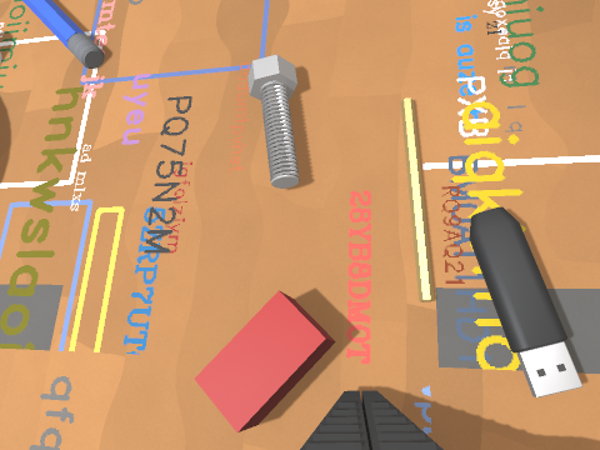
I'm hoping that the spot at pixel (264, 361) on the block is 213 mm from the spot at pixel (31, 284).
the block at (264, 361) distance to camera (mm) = 125
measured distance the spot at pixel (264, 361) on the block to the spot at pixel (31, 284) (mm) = 103
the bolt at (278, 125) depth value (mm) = 154
